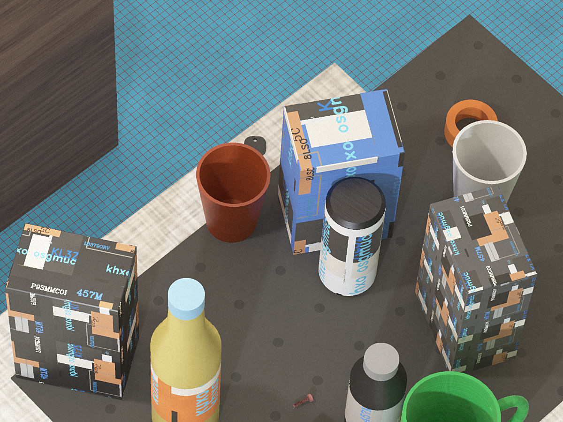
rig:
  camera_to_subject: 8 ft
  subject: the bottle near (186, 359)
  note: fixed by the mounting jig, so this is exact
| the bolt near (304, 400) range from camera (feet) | 9 |
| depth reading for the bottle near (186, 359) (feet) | 8 |
